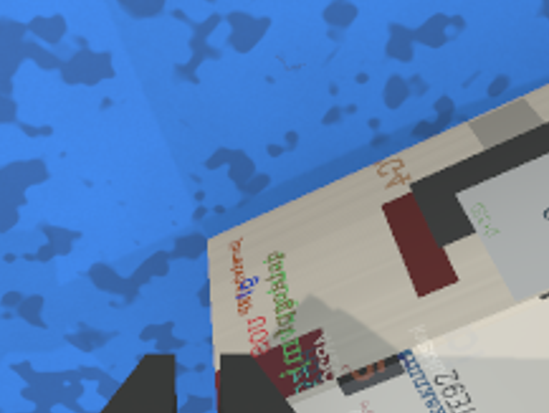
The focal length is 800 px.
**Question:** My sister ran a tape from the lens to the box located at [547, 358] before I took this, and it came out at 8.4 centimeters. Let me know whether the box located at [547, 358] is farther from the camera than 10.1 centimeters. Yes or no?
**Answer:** No.

